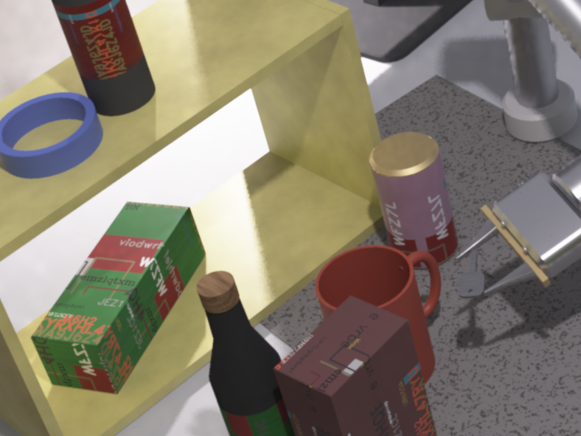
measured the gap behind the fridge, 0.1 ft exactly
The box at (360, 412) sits 4 ft from the camera.
